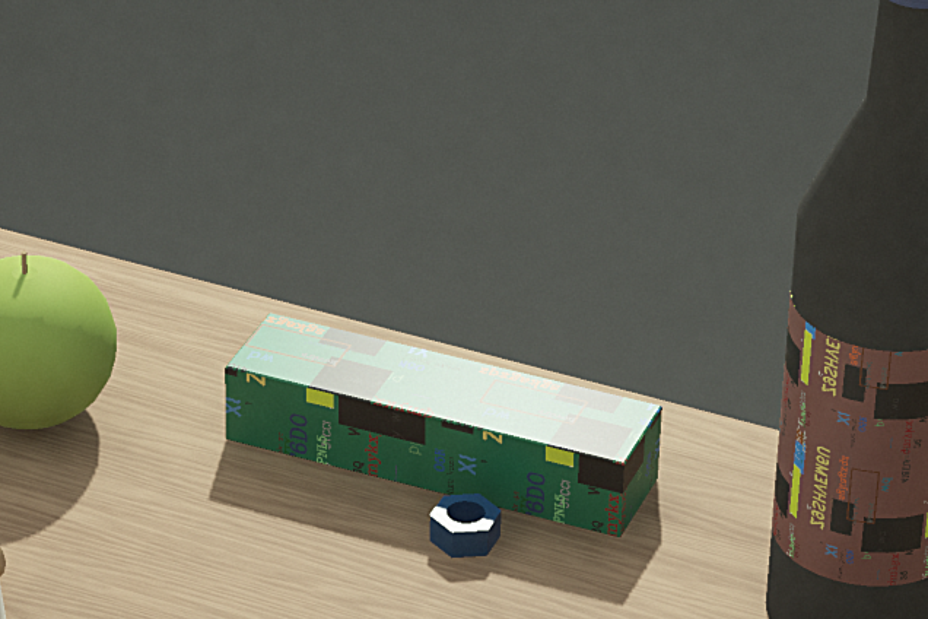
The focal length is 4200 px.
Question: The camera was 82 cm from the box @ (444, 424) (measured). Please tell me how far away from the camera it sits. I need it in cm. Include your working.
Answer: Distance: about 82.0 cm, as given
There's nothing to calculate: the depth is 82.0 cm.
